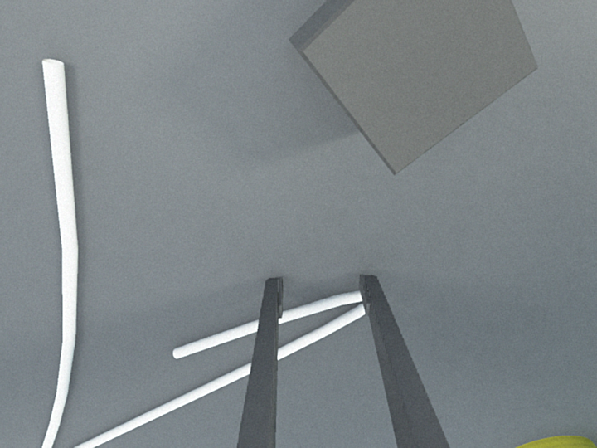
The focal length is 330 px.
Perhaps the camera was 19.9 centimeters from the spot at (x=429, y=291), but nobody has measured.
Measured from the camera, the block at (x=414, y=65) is 6.8 centimeters away.
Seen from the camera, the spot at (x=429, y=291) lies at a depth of 15.8 centimeters.
